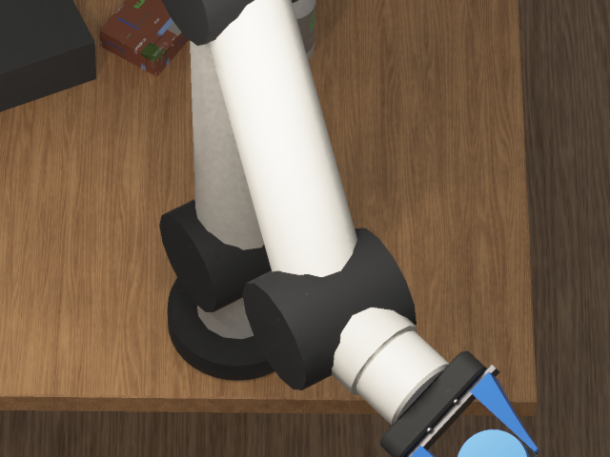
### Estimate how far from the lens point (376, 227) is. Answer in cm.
363 centimeters

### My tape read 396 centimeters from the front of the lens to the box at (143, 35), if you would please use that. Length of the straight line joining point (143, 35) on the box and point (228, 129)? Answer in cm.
55 centimeters

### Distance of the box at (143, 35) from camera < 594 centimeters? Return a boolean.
true

